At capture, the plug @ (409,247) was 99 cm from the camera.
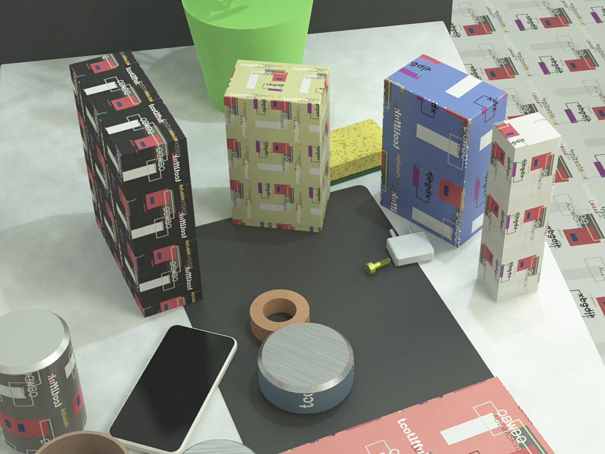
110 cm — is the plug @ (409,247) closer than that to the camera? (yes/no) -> yes
